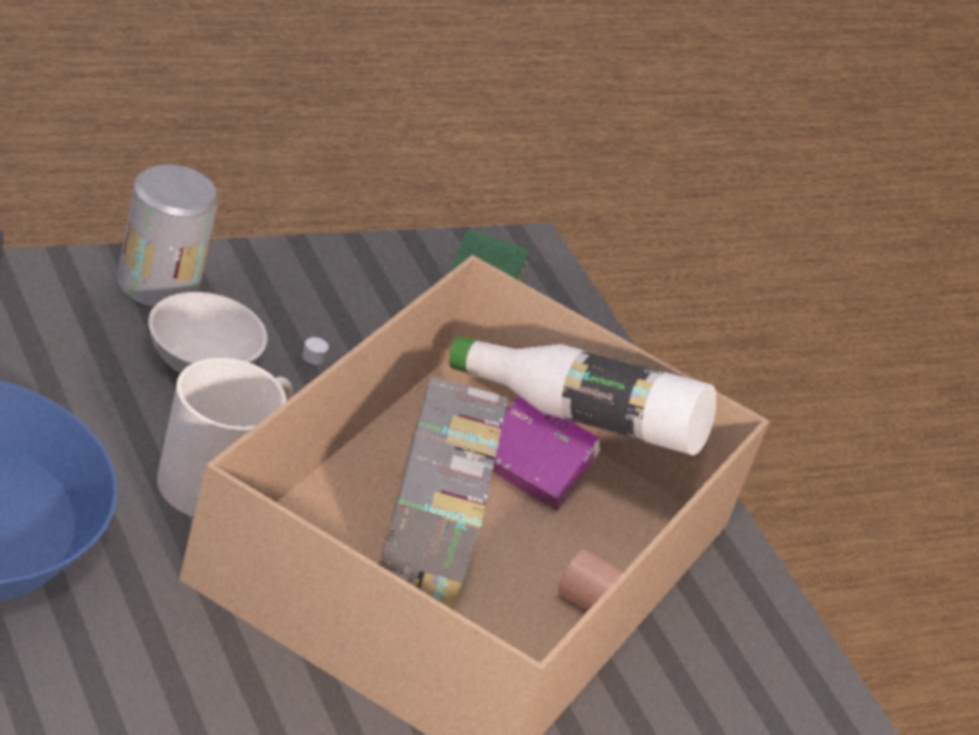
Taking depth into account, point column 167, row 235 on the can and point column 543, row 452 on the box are 0.38 m apart.
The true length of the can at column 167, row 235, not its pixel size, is 0.12 m.
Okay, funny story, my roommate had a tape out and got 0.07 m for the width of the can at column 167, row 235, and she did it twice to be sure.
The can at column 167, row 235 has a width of 0.07 m.
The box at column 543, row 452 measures 0.08 m across.
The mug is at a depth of 1.86 m.
